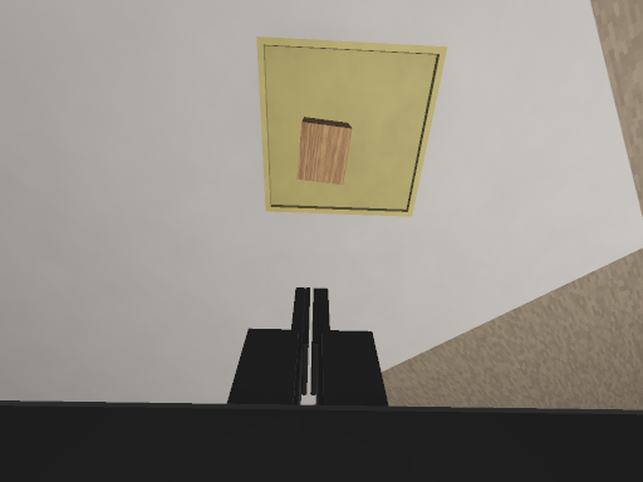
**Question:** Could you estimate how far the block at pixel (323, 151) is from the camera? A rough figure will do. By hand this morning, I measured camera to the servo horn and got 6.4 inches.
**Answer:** 11 inches.

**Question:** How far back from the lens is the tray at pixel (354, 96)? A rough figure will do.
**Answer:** 12 inches.

